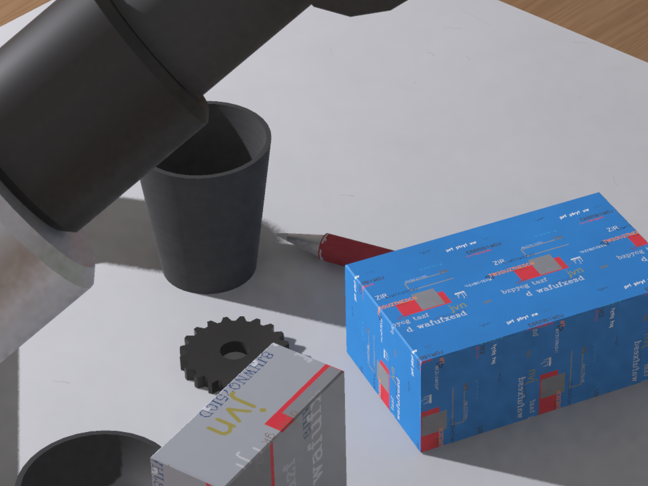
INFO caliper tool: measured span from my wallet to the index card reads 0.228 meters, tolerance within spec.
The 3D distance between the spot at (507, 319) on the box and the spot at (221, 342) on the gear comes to 0.172 meters.
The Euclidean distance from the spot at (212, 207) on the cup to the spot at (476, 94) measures 0.279 meters.
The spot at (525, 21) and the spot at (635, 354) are 0.391 meters apart.
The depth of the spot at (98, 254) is 1.353 meters.
